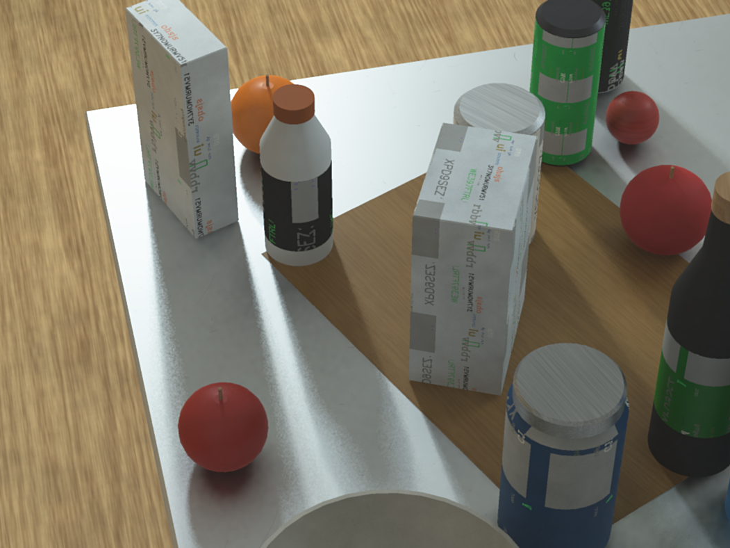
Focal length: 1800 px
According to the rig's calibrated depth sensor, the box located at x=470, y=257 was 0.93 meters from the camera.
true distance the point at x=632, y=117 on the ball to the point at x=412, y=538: 0.355 meters
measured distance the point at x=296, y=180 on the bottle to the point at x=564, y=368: 0.234 meters
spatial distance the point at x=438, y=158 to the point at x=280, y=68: 1.277 meters
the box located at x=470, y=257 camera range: 0.93 meters
